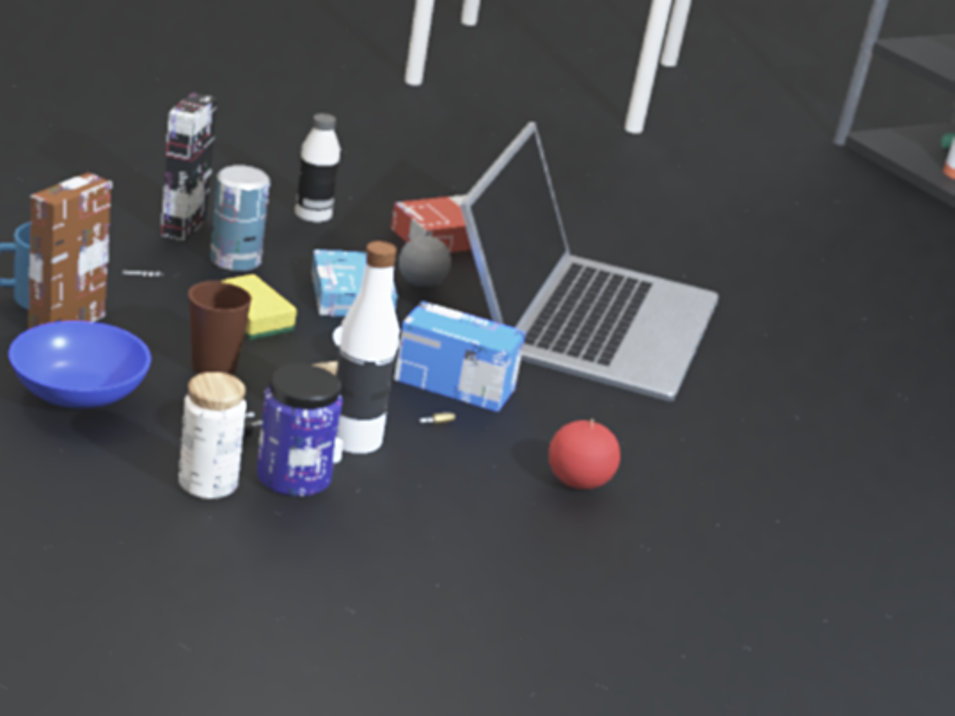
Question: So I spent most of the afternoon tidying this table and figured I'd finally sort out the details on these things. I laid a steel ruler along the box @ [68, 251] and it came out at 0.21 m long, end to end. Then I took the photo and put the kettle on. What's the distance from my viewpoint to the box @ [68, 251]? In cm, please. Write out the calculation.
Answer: True size = 21.0 cm (given)
Opposite edges: (67, 321), (70, 181)
Apparent size = sqrt((70 - 67)^2 + (321 - 181)^2) = 140 px
Focal length: about 1670 px
Distance = focal length * true size / apparent size = 1670 * 21.0 / 140 = 250.5 cm
